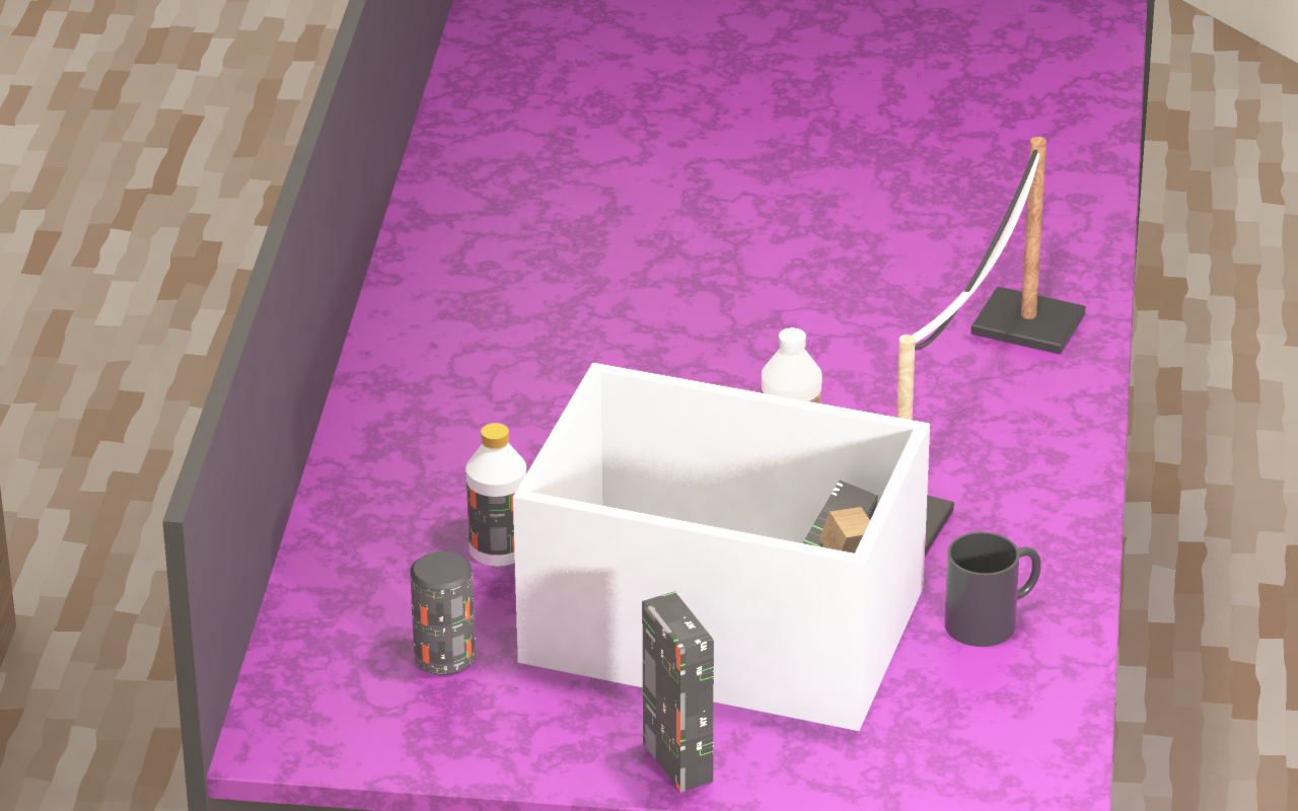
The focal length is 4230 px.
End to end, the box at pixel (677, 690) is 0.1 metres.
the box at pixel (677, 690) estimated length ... 0.1 metres.
